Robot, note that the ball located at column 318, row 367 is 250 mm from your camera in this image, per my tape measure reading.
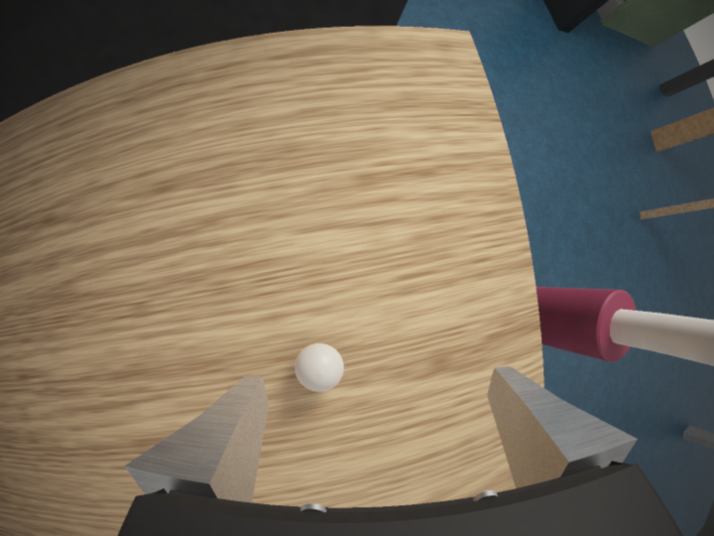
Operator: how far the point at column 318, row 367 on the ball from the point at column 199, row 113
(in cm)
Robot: roughly 24.8 cm
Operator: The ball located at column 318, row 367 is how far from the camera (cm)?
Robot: 25 cm
